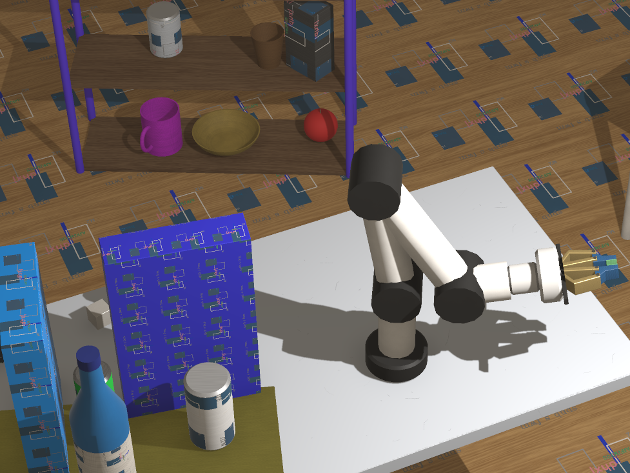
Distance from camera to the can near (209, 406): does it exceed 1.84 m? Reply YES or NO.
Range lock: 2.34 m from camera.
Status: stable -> YES.
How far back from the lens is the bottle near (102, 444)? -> 2.21 m.
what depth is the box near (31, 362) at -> 2.21 m.
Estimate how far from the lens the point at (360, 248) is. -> 2.71 m.
